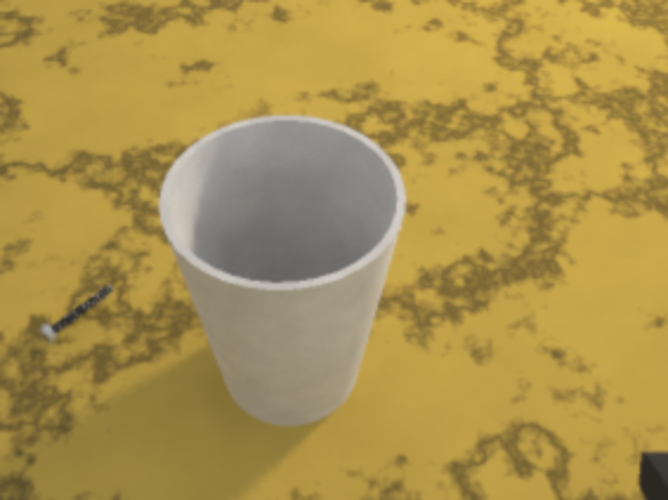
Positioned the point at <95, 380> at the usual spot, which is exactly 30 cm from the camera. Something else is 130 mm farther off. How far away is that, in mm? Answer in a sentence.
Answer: It works out to 430 mm.
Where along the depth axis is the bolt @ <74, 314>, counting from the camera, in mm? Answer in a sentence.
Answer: The camera sees the bolt @ <74, 314> at a depth of 313 mm.
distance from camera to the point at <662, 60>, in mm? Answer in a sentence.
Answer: Along the camera's viewing axis, the point at <662, 60> is 439 mm out.
